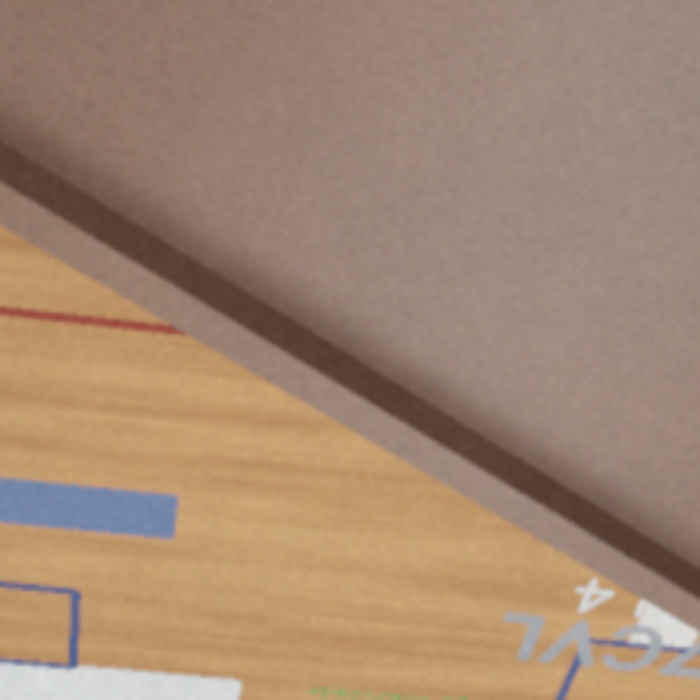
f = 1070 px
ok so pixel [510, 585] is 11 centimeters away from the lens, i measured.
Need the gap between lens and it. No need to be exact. 11 centimeters.
